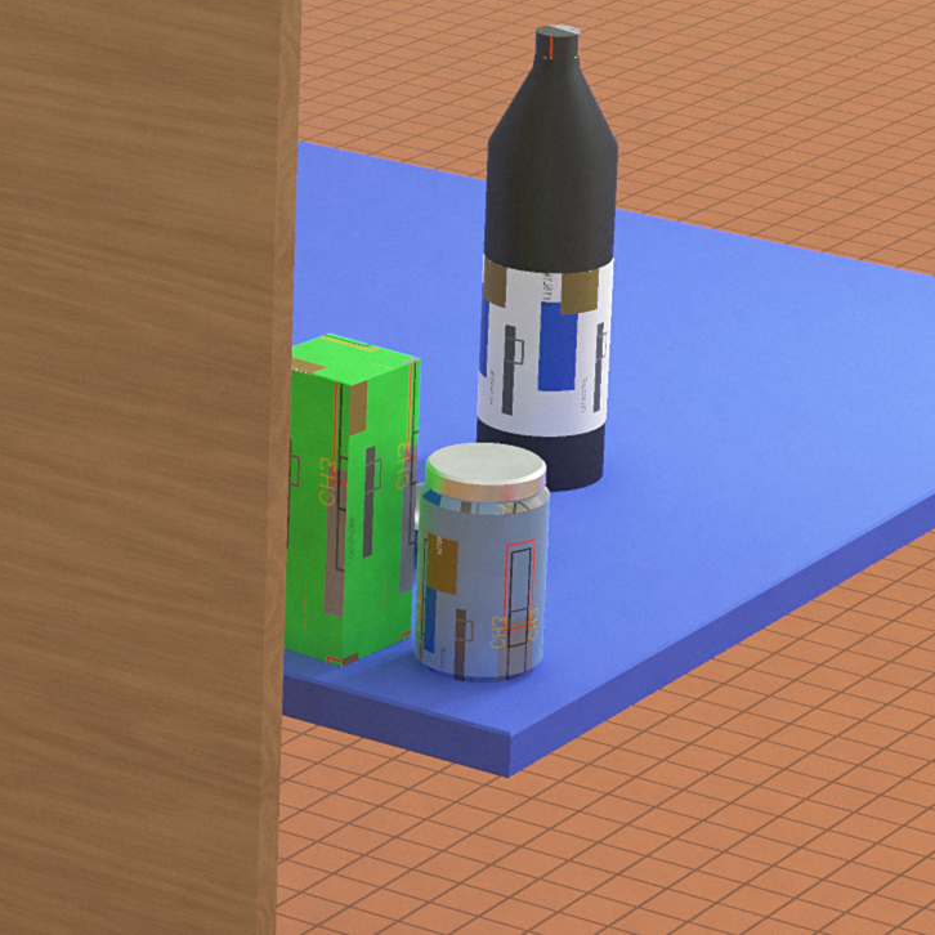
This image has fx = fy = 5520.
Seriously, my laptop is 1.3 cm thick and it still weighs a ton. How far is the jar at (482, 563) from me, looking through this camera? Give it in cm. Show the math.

Actual size ≈ 14.7 cm
Edges: (477, 682), (486, 444)
Size in pixels = √((486 − 477)² + (682 − 444)²) = 238 px
Distance from the camera = focal length × actual size ÷ size in pixels = 5520 × 14.7 ÷ 238 = 340.9 cm
